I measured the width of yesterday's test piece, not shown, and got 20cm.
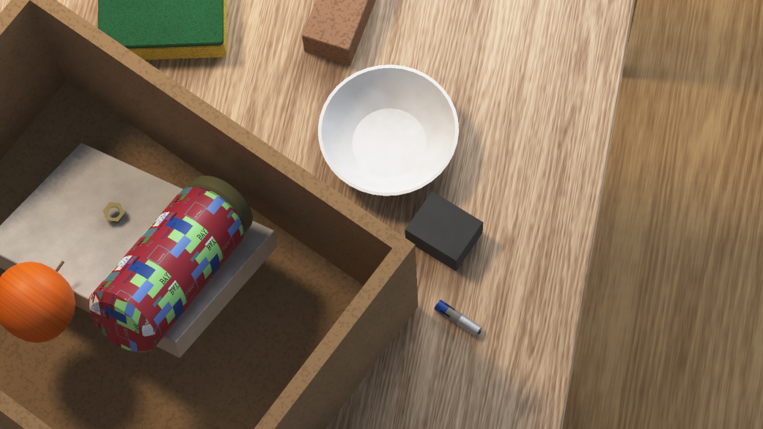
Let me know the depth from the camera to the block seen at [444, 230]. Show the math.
Physical span ≈ 5.7 cm
Edges: (416, 213), (471, 248)
Span in pixels = √((471 − 416)² + (248 − 213)²) = 65 px
Focal length ≈ 1970 px
Distance from the camera = focal length × physical span ÷ span in pixels = 1970 × 5.7 ÷ 65 = 172.8 cm
